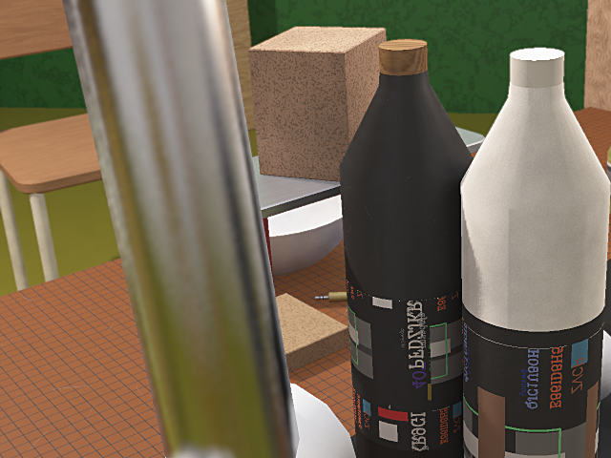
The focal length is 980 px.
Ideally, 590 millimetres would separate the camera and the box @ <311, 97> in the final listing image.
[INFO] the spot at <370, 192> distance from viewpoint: 611 millimetres
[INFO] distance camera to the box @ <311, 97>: 673 millimetres
